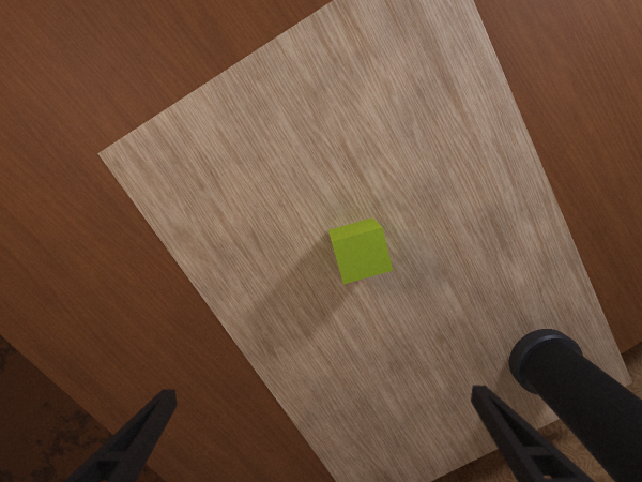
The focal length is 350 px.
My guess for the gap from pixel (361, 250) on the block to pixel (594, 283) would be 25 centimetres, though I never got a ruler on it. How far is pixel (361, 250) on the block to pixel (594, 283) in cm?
32.8
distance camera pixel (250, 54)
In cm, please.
38.3
